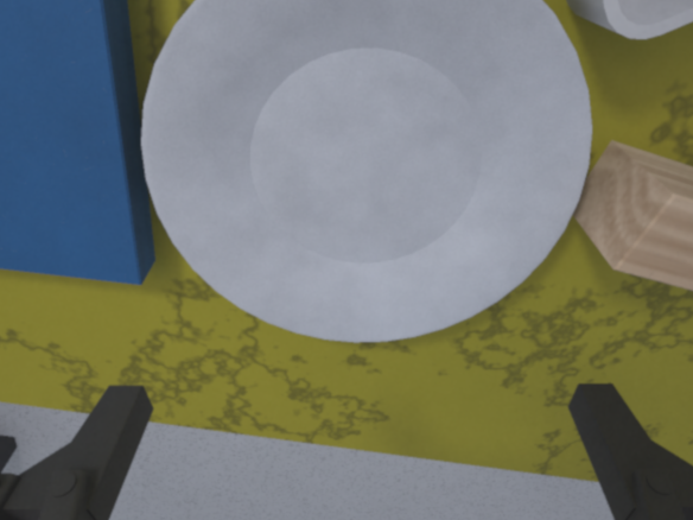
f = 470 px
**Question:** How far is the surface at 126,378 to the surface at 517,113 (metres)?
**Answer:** 0.287 meters

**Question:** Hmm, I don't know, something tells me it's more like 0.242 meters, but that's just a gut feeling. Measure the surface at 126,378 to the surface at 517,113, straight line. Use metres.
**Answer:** 0.287 meters

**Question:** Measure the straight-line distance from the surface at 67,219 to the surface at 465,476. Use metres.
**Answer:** 1.681 meters

